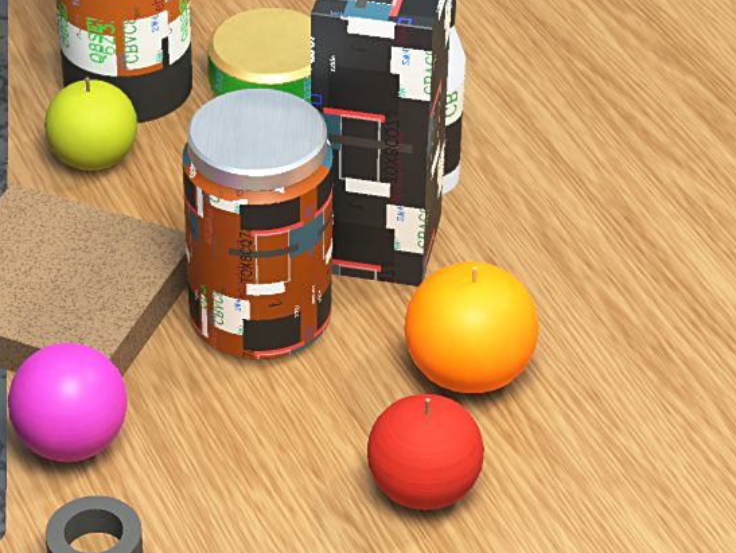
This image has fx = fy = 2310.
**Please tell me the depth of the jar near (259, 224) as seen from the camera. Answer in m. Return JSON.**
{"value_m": 1.3}

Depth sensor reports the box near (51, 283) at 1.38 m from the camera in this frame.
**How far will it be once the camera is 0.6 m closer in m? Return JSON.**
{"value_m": 0.78}

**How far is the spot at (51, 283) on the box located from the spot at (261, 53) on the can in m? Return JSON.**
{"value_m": 0.26}

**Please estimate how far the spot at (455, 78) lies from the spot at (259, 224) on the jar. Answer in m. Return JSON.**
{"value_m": 0.2}

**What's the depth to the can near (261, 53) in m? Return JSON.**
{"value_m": 1.55}

